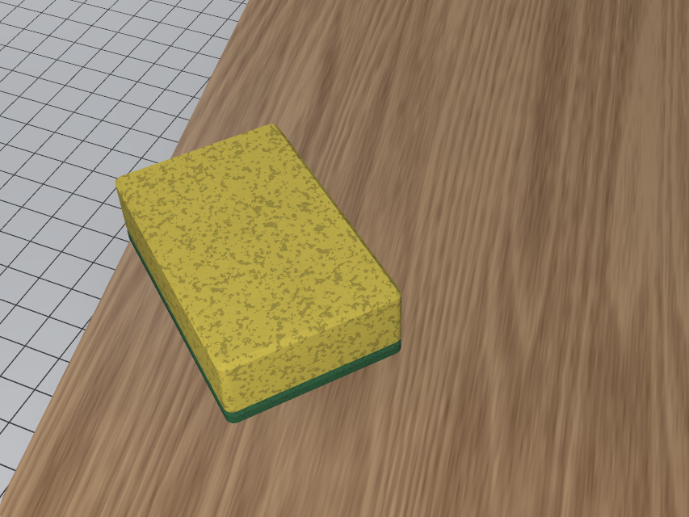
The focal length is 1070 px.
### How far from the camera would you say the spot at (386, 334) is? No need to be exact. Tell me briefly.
Close to 41 cm.

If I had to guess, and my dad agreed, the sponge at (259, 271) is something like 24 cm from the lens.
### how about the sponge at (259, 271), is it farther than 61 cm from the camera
No.

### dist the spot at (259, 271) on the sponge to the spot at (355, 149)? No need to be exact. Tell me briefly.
That's roughly 12 cm.

